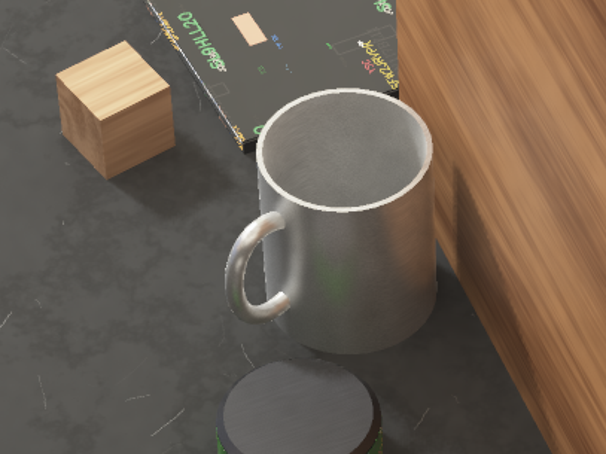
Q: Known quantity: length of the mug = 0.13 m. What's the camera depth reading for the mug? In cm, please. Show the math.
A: True span = 13.0 cm (given)
Edge pixels: (330, 90), (330, 352)
Span in pixels = 352 - 90 = 262 px
Focal length ~ 4250 px
Depth = focal length * true span / span in pixels = 4250 * 13.0 / 262 = 210.9 cm
